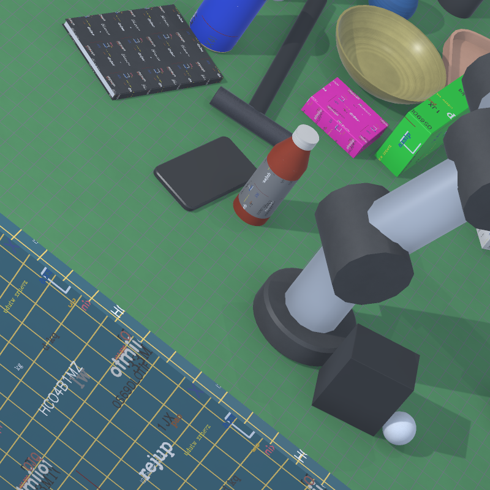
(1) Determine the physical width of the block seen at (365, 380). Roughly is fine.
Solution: 11 cm
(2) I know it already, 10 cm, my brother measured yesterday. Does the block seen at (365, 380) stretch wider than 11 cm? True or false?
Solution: False
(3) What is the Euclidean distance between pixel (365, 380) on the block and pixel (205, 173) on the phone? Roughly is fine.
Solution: 34 cm
